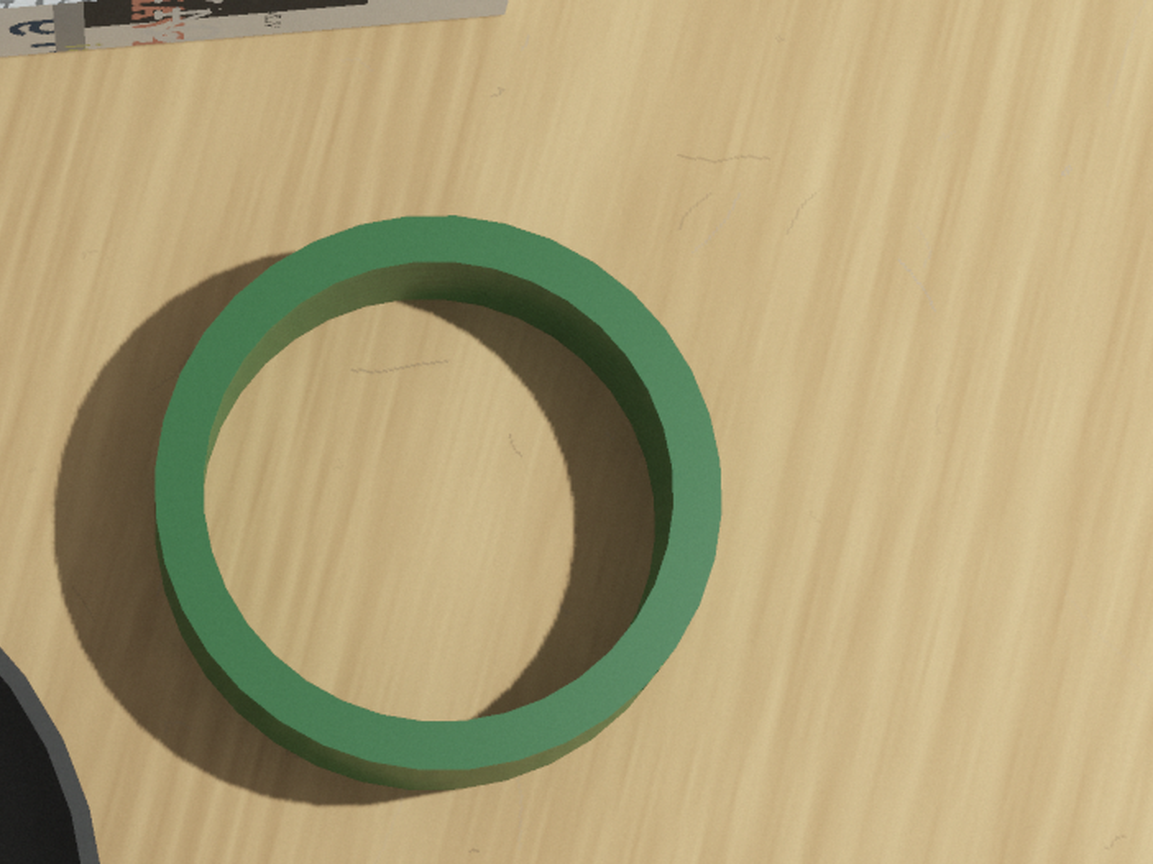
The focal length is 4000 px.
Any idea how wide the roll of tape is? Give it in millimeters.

roughly 91 mm

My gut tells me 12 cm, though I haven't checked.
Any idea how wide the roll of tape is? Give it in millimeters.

roughly 91 mm

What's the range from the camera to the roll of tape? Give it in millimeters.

roughly 660 mm

